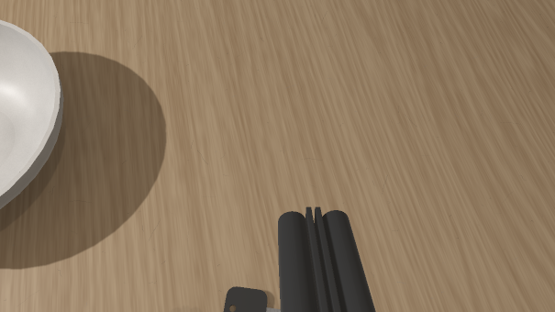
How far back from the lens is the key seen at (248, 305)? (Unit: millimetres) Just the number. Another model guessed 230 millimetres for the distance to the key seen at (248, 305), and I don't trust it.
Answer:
231
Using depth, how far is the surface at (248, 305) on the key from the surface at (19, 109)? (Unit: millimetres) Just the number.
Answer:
213
